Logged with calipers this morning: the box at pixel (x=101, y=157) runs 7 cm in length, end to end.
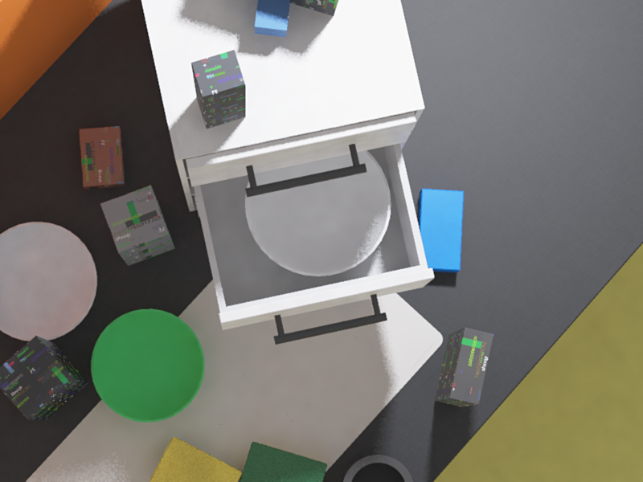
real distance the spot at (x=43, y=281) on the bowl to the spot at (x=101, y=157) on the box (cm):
16
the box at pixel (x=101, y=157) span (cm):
7
